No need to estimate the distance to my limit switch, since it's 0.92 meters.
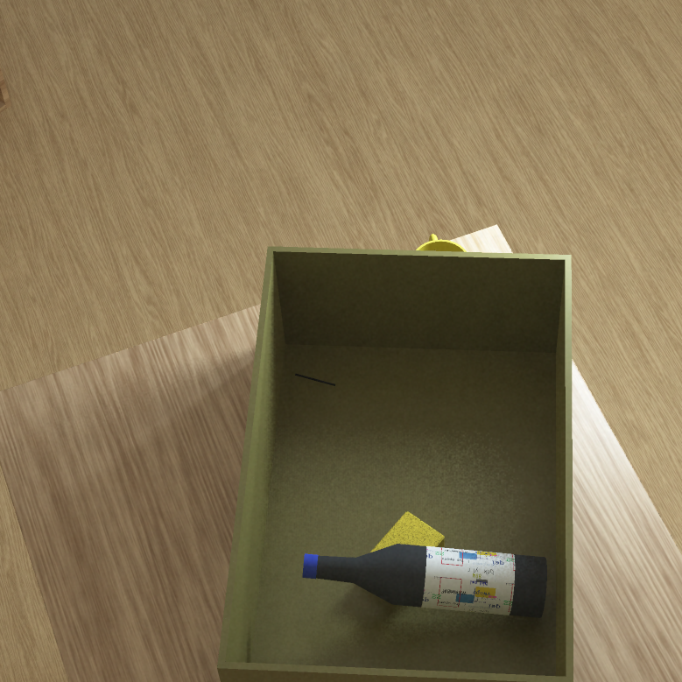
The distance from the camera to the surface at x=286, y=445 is 2.38 meters.
